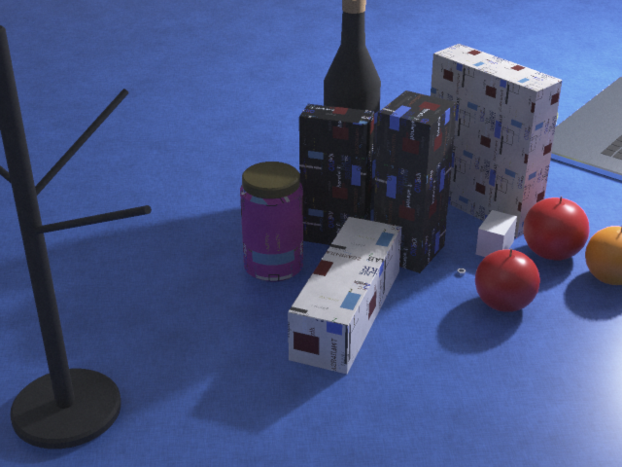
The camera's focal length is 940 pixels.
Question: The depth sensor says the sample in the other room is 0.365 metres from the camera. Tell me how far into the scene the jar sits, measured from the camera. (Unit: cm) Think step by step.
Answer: True span ≈ 14.9 cm
Endpoints: (271, 161), (271, 281)
Span in the image = 281 − 161 = 120 px
Depth = focal length × true span ÷ span in the image = 940 × 14.9 ÷ 120 = 116.7 cm
